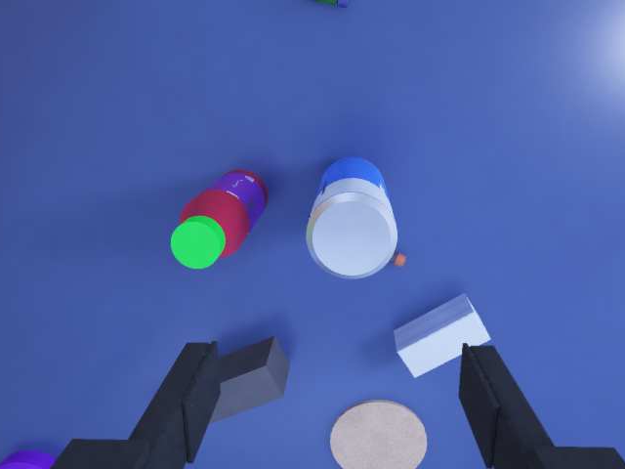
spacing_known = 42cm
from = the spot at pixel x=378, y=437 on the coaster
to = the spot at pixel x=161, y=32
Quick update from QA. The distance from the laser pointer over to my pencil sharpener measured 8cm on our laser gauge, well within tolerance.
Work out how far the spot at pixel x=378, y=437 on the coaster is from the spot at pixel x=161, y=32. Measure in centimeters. 42 cm
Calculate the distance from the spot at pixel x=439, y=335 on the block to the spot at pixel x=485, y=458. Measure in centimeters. 26.9 cm
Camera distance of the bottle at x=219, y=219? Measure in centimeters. 32.6 cm
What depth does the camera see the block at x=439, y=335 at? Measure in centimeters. 41.9 cm
